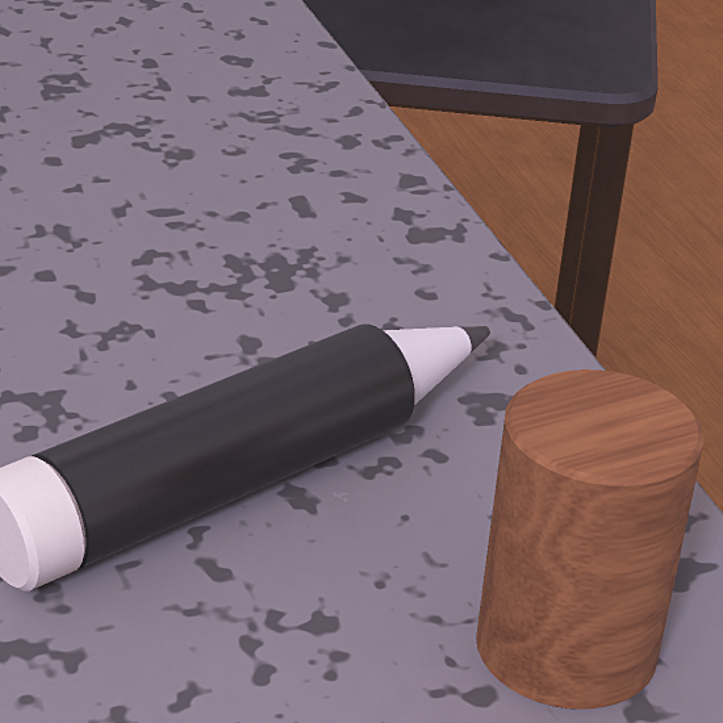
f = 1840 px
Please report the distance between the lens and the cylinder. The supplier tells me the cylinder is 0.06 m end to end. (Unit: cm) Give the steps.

True span = 6.0 cm (from the question)
Edge pixels: (567, 708), (611, 372)
Apparent span = sqrt((611 - 567)**2 + (708 - 372)**2) = 339 px
Distance = focal length * true span / apparent span = 1840 * 6.0 / 339 = 32.6 cm
